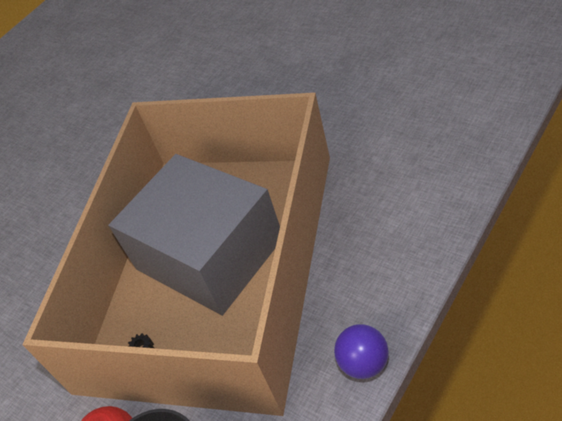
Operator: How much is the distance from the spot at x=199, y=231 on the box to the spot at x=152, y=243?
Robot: 0.057 m
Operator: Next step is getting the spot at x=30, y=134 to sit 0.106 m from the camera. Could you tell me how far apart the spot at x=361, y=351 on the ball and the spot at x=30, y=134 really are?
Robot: 0.733 m
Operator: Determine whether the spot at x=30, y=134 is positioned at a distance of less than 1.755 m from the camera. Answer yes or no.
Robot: yes
